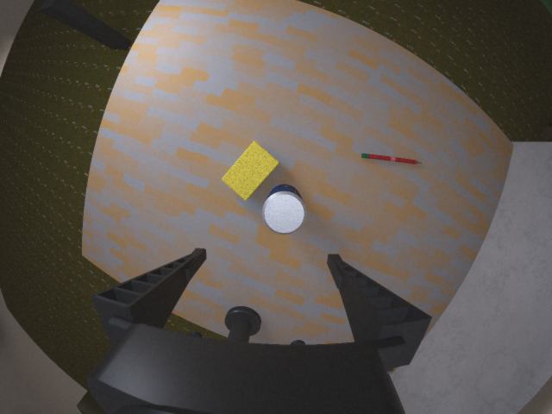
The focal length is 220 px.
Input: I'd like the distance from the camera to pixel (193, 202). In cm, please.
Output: 45.4 cm.
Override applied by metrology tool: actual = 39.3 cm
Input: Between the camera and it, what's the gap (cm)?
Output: The stated value is 39.3 cm.
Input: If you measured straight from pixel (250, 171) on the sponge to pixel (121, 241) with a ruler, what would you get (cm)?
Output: 34.8 cm
